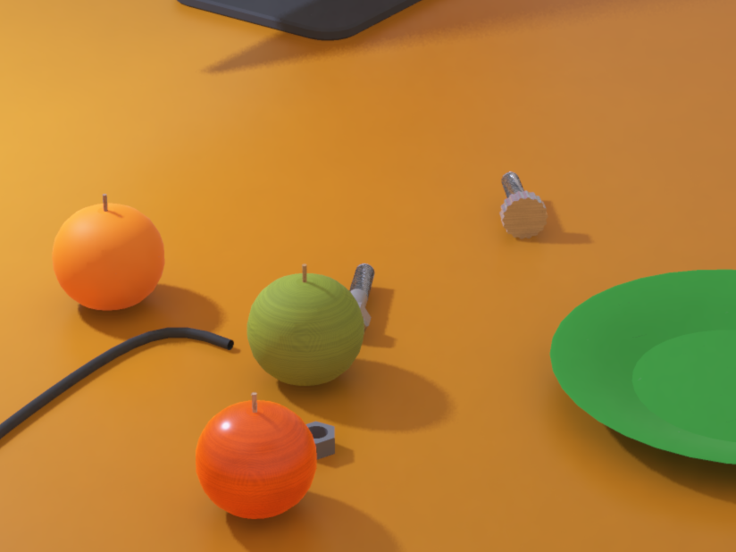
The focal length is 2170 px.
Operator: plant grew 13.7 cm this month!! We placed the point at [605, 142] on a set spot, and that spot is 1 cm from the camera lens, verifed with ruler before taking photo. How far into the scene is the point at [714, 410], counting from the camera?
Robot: 116.6 cm
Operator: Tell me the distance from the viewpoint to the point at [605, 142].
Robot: That 1 cm doesn't fit this picture. I'd estimate 148.6 cm.
